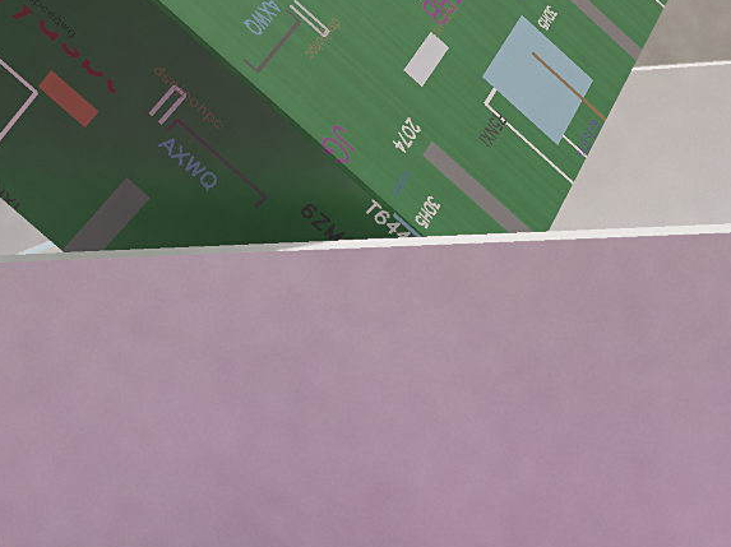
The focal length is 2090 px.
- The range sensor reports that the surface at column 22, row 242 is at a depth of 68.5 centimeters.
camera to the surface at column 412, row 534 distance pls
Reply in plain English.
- The distance between the lens and the surface at column 412, row 534 is 39.6 centimeters.
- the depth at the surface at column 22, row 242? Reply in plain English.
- The scene depth at the surface at column 22, row 242 is 68.5 centimeters.
